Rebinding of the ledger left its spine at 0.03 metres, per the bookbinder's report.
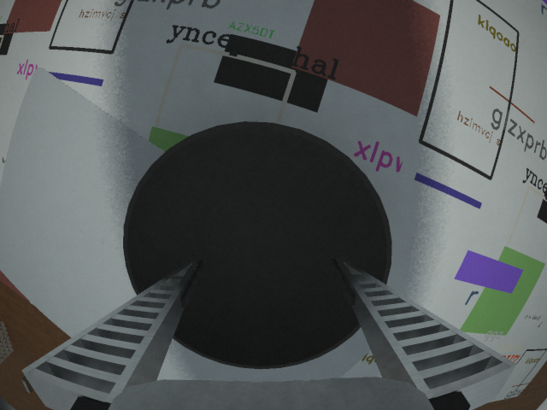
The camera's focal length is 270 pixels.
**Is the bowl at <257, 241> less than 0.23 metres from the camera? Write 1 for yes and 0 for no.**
1

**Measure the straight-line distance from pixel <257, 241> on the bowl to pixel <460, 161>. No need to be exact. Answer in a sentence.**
The vector from pixel <257, 241> on the bowl to pixel <460, 161> has a length of 0.16 metres.

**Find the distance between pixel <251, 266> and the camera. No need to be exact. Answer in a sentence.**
Seen from the camera, pixel <251, 266> lies at a depth of 0.19 metres.

